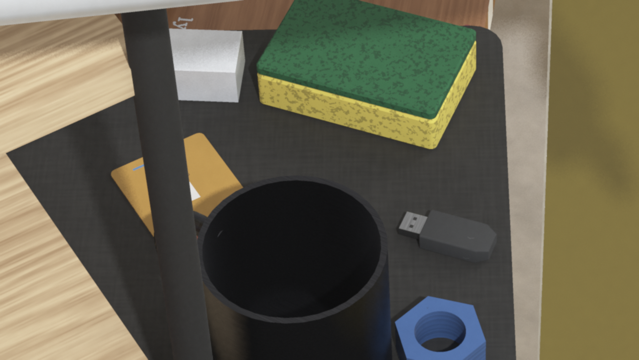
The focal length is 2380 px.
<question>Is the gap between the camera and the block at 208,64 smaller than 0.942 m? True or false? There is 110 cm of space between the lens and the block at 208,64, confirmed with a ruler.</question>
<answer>False</answer>
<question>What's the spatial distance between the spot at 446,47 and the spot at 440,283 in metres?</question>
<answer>Approx. 0.121 m</answer>
